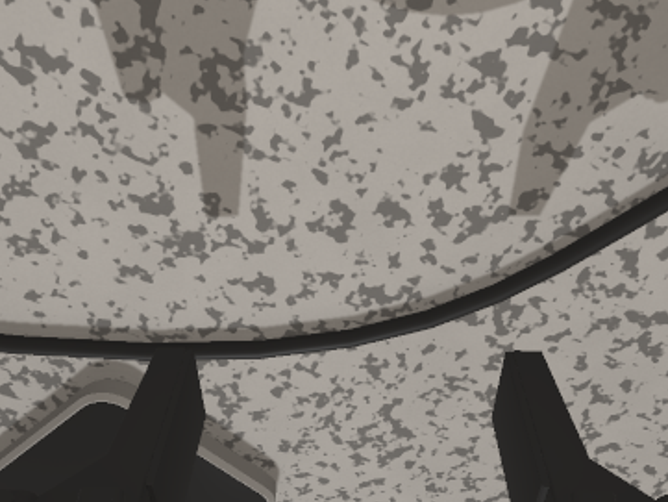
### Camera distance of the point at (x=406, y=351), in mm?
172 millimetres

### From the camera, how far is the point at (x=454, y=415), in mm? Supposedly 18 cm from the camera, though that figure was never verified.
186 millimetres

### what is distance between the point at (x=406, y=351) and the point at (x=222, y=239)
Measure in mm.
60 millimetres

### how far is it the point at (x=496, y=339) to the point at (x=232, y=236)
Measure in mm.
77 millimetres

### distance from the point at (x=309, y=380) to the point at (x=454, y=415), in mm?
45 millimetres

